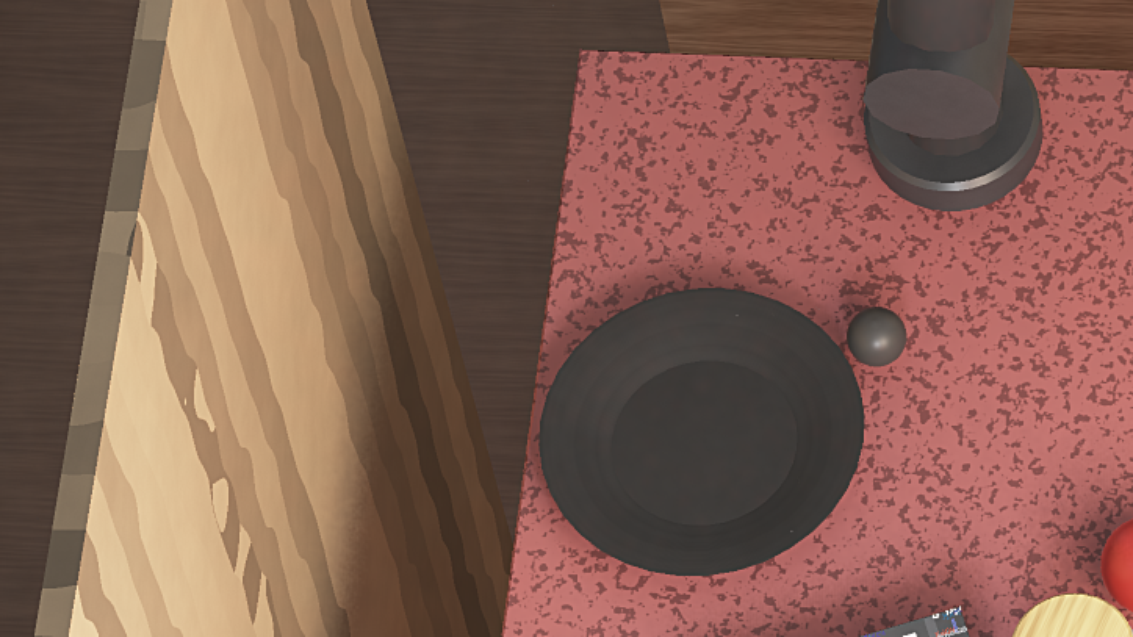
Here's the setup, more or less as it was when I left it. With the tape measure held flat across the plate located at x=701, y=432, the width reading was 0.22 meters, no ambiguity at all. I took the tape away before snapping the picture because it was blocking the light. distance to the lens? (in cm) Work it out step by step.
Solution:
True span = 22.0 cm (as stated)
Edges: (540, 431), (863, 431)
Apparent span = 863 − 540 = 323 px
Focal length ≈ 8190 px
Distance = focal length × true span / apparent span = 8190 × 22.0 / 323 = 557.8 cm
